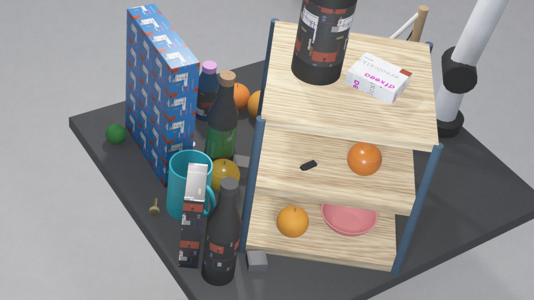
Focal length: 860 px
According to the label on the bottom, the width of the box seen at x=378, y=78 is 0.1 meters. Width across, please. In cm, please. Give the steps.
Physical size: about 10.0 cm (your figure)
Answer: 10.0 cm
